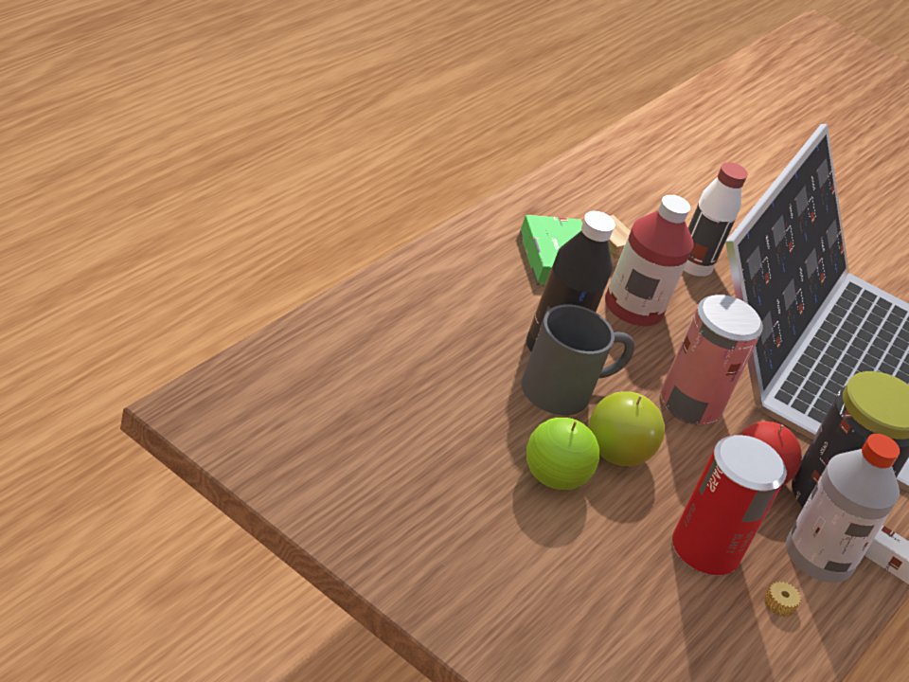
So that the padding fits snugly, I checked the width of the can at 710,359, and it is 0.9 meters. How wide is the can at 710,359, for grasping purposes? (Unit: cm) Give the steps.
0.9 meters can't be right, so I'll go by the picture.
Distance from the camera: about 157.9 cm
Endpoints: (681, 345), (741, 374)
Apparent size = sqrt((741 - 681)^2 + (374 - 345)^2) = 67 px
Focal length: about 1620 px
Physical size = distance from the camera * apparent size / focal length = 157.9 * 67 / 1620 = 6.5 cm
